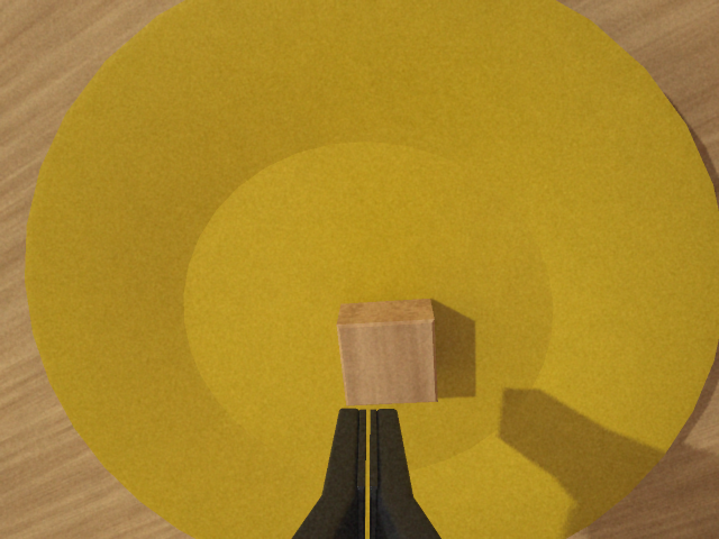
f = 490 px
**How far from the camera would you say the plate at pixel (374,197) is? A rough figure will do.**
17 centimetres

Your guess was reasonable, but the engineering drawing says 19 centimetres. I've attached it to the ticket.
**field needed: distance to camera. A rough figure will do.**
19 centimetres

